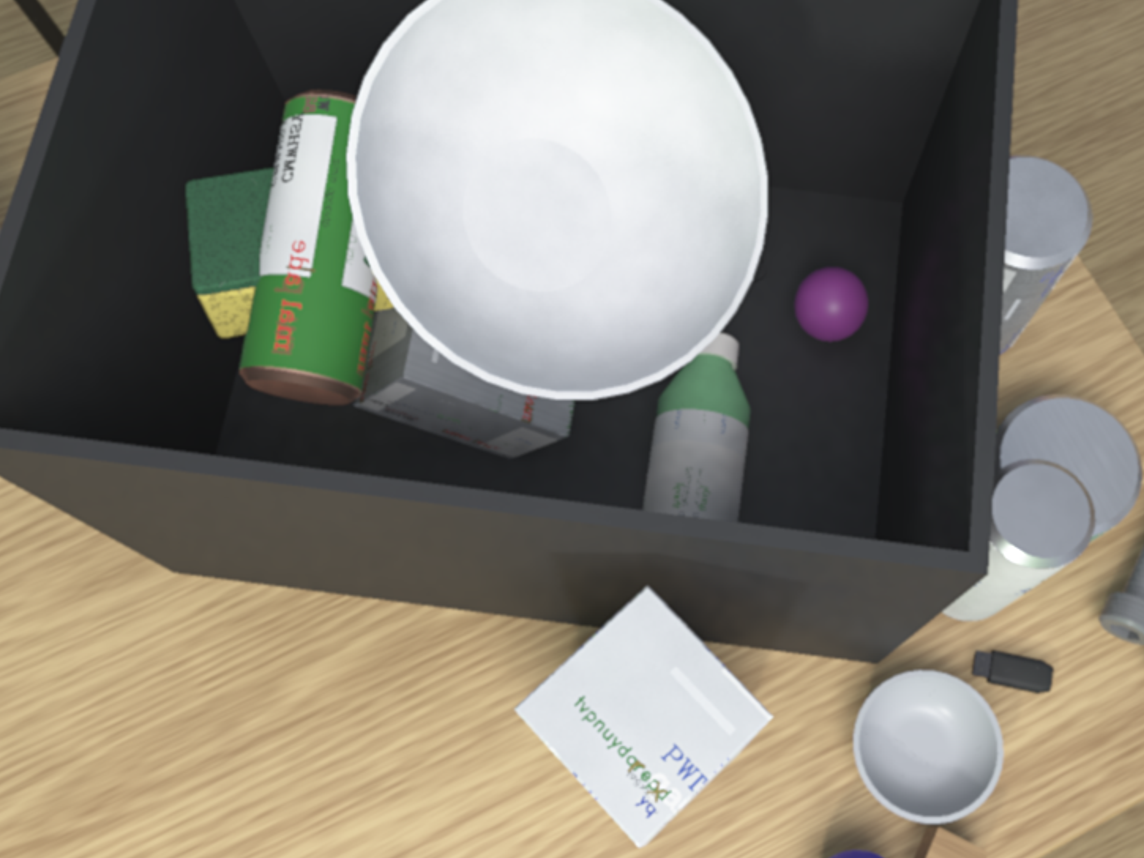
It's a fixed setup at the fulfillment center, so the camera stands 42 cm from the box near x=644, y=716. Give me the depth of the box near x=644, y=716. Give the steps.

Distance from the camera ≈ 42.0 cm (your figure)
There's nothing to calculate: the depth is 42.0 cm.
